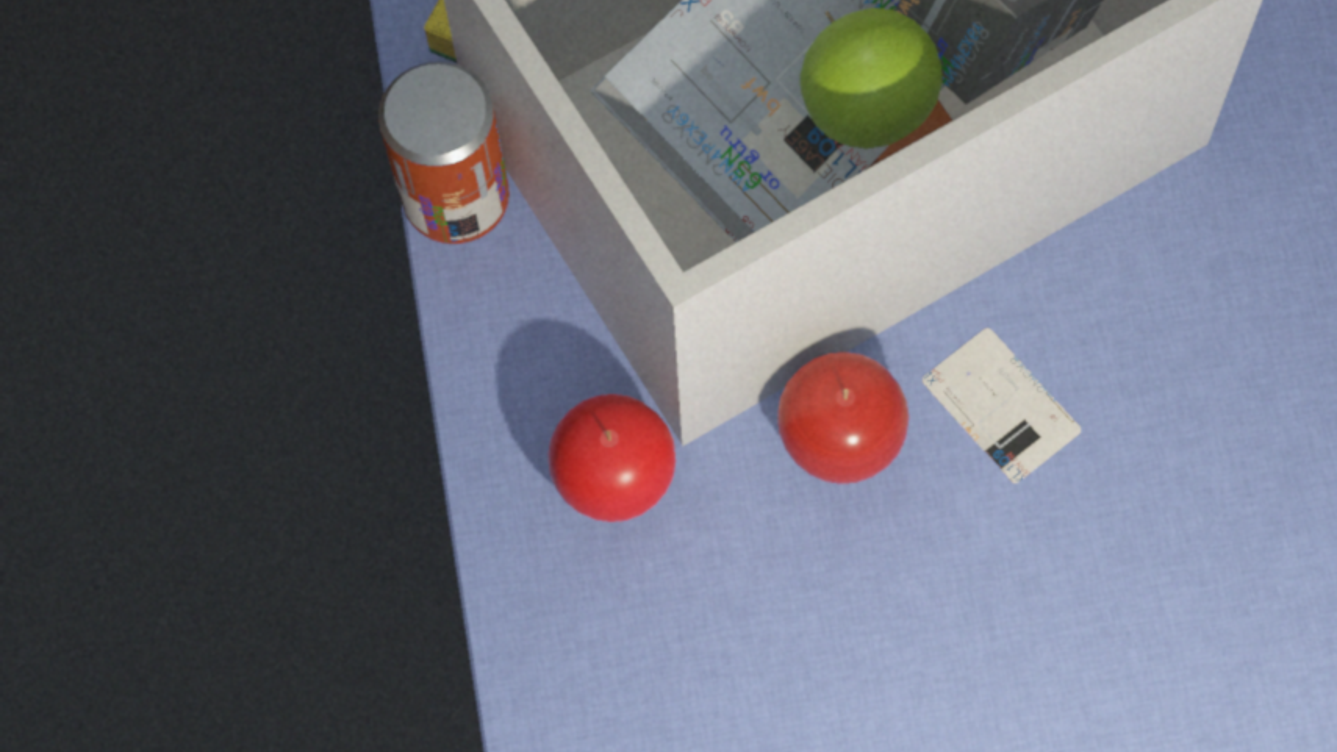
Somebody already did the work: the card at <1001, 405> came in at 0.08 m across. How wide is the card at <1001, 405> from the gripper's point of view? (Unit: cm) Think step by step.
True size = 8.0 cm, as given
No estimate is needed, so the answer is 8.0 cm.
